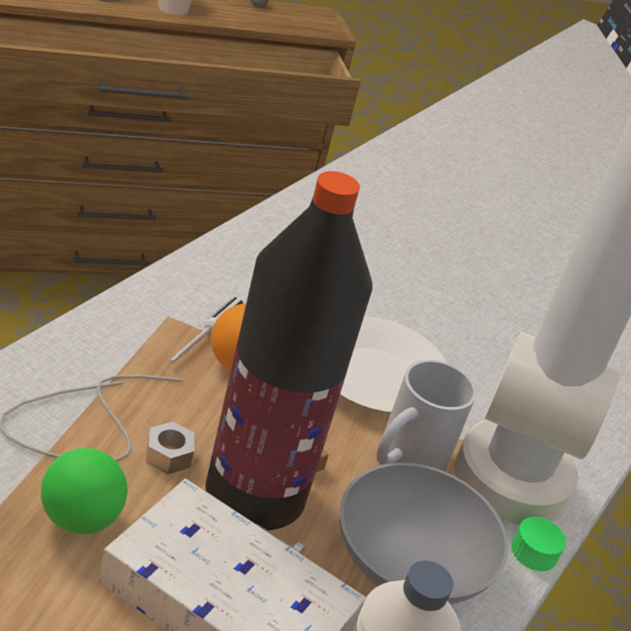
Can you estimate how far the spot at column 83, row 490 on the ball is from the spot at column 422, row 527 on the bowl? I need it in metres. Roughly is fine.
0.3
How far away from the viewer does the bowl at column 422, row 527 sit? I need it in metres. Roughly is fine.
0.93
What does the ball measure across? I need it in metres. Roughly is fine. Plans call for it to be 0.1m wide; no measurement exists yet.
0.06
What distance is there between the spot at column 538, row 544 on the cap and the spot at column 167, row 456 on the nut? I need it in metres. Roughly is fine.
0.32
